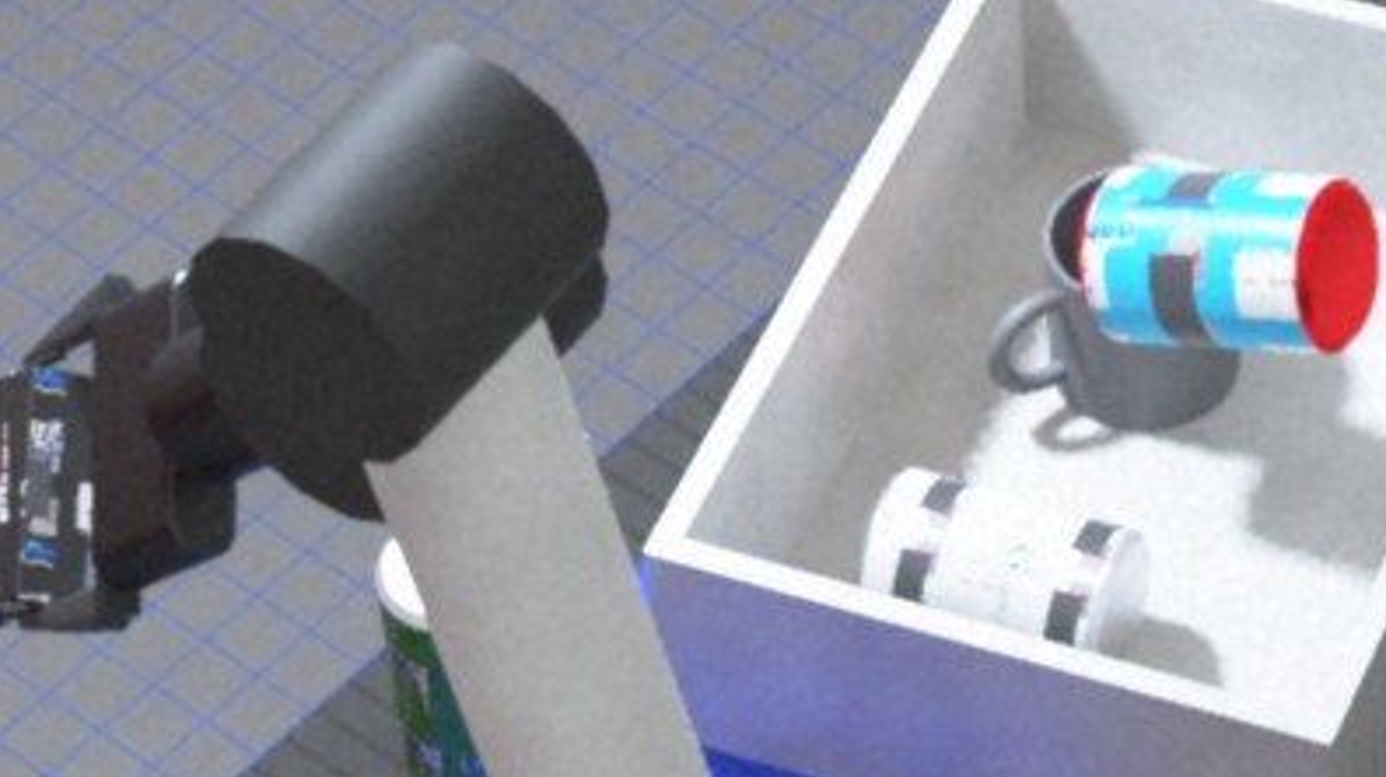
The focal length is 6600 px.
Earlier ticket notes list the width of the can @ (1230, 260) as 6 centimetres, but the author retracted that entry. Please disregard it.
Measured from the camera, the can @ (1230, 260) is 275 centimetres away.
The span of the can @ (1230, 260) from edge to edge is 7 centimetres.
